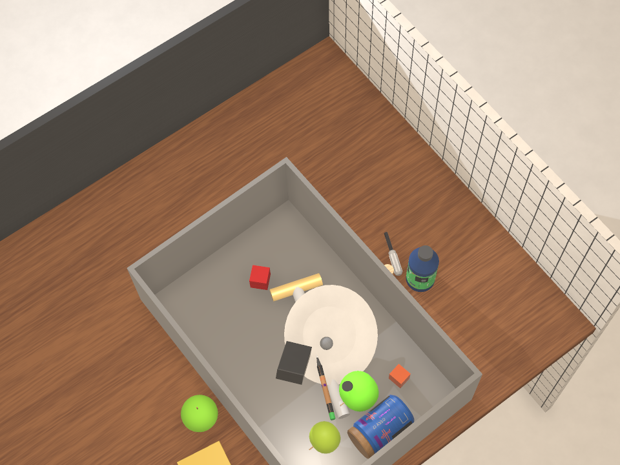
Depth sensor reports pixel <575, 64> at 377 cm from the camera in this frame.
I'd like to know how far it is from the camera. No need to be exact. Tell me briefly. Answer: The camera sees pixel <575, 64> at a depth of 377 cm.
